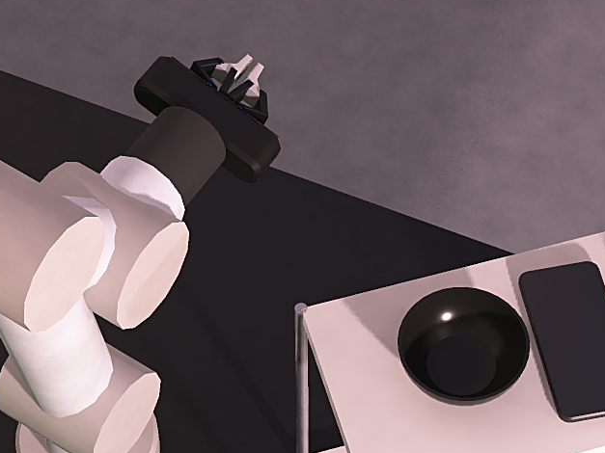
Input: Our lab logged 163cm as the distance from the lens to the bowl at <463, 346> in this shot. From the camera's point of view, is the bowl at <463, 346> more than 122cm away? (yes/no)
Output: yes
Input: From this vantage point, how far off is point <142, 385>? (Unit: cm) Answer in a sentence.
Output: The distance between the lens and point <142, 385> is 177cm.
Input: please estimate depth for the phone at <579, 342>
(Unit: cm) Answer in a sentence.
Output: The camera sees the phone at <579, 342> at a depth of 163cm.
